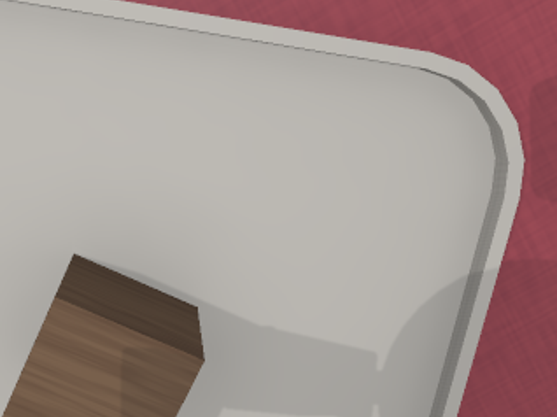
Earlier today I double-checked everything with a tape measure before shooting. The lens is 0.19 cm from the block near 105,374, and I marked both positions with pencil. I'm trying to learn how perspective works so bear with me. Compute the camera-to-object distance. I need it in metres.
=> It looks closer to 0.191 m, so I'd double-check that 0.19 cm.
